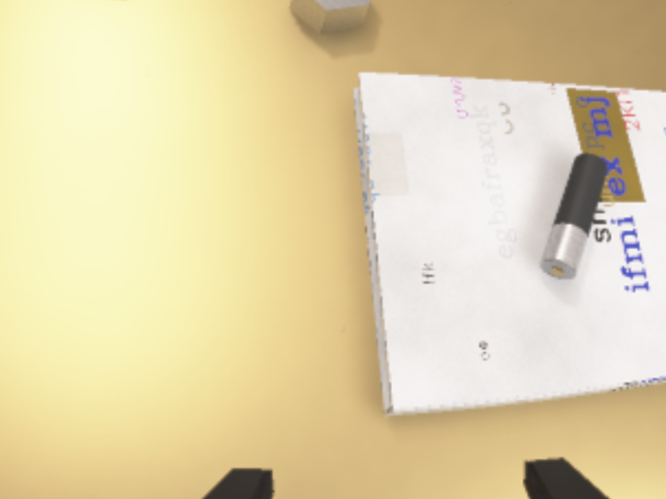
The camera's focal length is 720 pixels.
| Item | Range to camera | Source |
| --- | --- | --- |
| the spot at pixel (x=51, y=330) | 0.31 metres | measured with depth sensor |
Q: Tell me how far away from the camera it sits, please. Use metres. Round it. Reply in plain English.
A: That's 0.31 metres.
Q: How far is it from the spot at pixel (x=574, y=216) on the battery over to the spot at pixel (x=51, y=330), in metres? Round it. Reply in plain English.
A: 0.25 metres
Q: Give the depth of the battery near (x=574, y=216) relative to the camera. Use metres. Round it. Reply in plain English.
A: The camera is 0.34 metres from the battery near (x=574, y=216).
